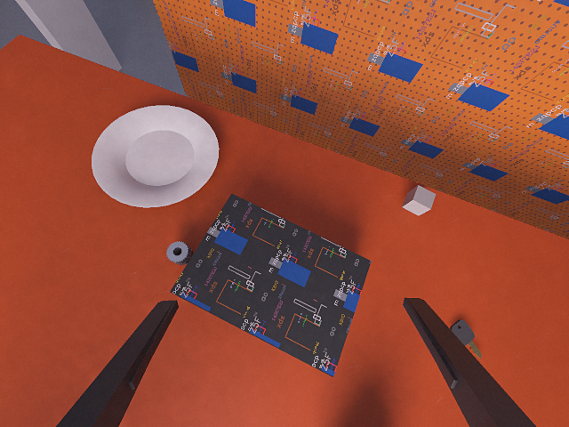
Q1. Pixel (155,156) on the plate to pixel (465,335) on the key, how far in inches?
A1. 17

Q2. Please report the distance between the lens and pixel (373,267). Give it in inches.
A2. 11.5

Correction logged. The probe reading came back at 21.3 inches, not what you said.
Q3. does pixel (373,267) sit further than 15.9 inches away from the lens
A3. Yes.

